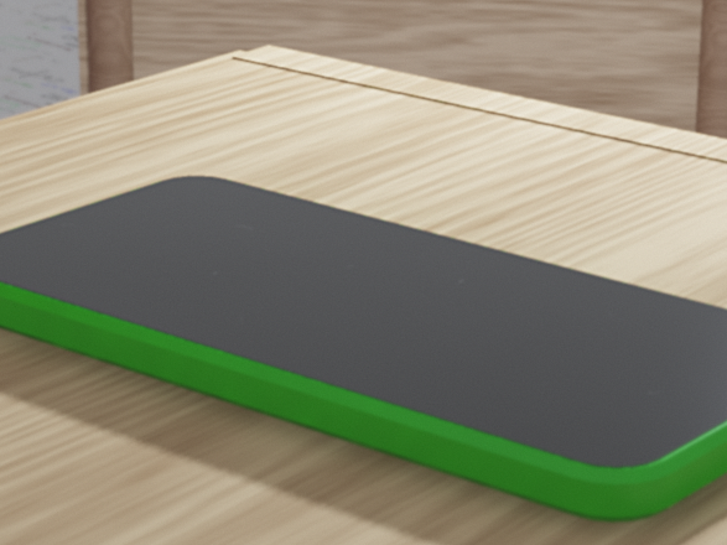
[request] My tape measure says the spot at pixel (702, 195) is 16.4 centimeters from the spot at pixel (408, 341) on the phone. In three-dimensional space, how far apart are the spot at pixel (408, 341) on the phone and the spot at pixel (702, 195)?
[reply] 16.4 centimeters
